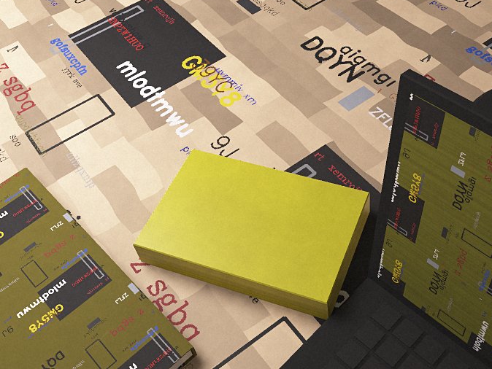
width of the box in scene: 108 mm
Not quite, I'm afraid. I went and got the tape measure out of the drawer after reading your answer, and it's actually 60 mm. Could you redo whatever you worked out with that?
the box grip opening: 60 mm
